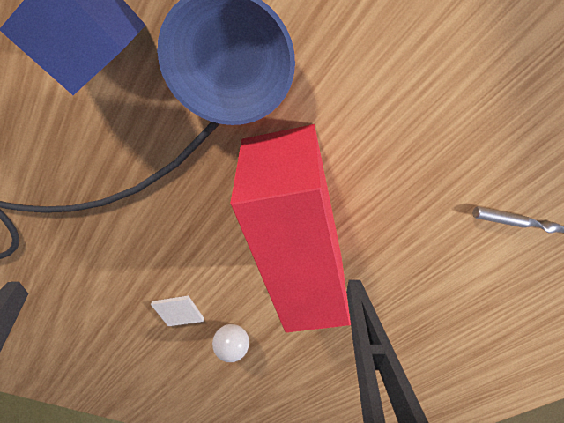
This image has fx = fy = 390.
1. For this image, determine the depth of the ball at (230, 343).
The distance between the lens and the ball at (230, 343) is 441 mm.
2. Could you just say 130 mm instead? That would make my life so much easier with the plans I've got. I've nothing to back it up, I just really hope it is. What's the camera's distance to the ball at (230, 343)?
The z-distance from the camera to the ball at (230, 343) is 441 mm.
